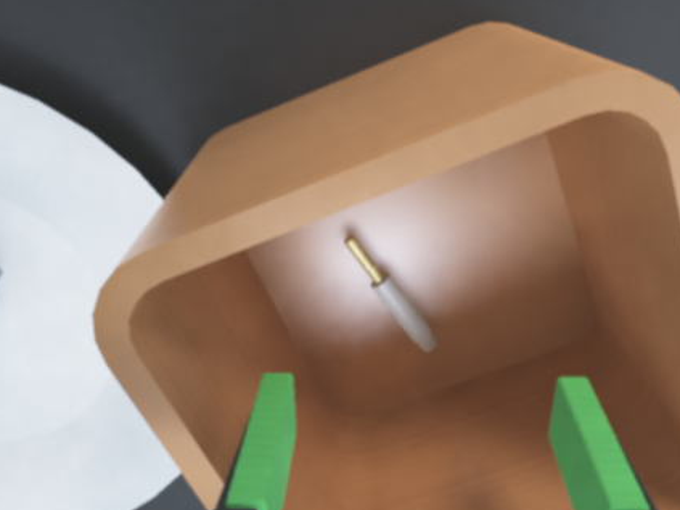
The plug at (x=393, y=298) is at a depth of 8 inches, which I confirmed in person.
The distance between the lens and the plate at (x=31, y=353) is 9 inches.
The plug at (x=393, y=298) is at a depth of 8 inches.
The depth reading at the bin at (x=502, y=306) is 8 inches.
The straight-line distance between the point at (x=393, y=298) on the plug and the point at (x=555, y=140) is 3 inches.
